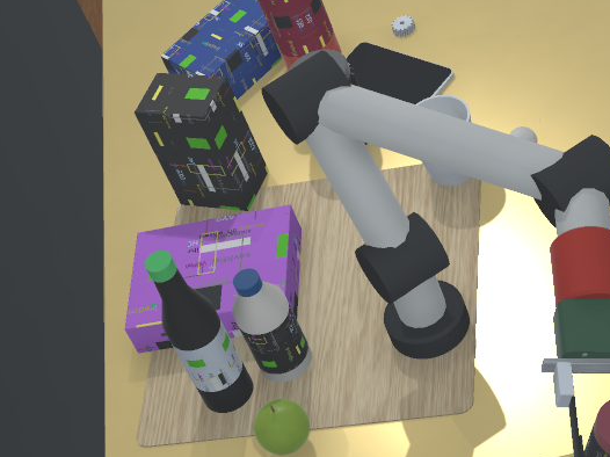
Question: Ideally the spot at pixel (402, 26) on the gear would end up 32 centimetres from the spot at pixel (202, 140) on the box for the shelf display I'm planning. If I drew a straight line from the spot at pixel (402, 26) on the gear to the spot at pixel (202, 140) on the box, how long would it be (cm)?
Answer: 36 cm

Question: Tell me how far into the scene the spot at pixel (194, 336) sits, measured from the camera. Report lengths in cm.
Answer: 202 cm

